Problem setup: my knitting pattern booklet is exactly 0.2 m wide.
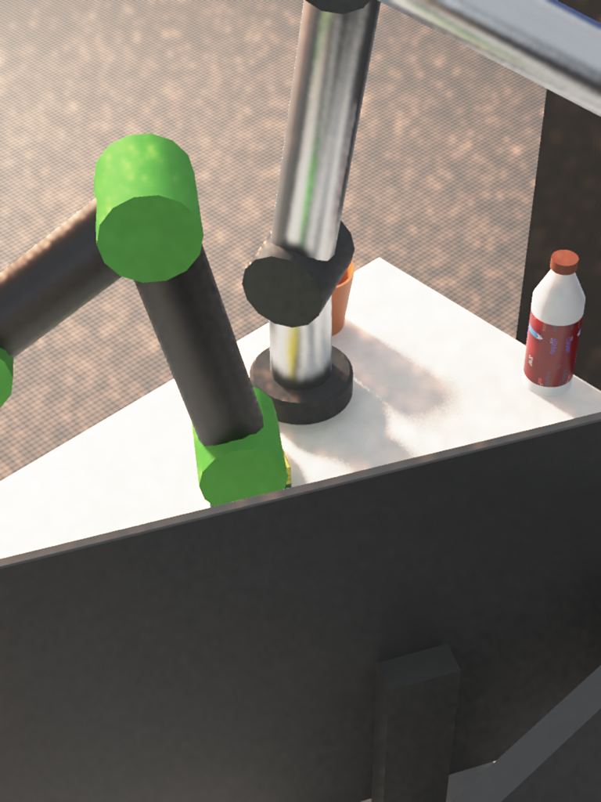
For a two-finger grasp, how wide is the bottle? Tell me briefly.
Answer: My estimate is 0.06 m.
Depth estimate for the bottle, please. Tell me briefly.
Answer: Roughly 1.51 m.
